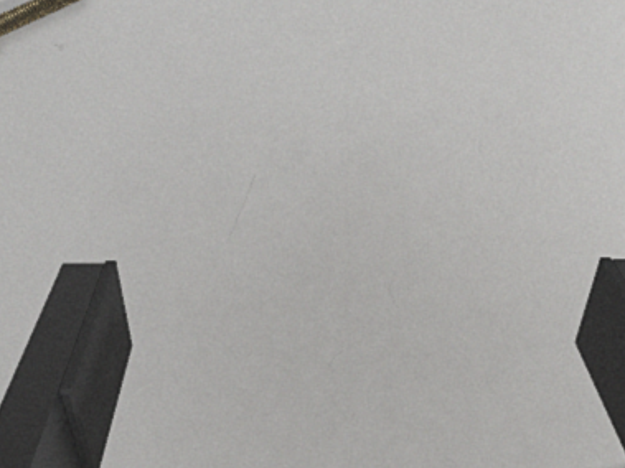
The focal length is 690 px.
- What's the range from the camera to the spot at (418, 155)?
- Roughly 0.301 meters.
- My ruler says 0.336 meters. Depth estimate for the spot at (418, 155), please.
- 0.336 meters.
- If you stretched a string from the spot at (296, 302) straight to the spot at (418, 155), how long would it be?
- Roughly 0.098 meters.
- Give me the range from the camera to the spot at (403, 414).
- Roughly 0.389 meters.
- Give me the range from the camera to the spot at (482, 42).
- Roughly 0.318 meters.
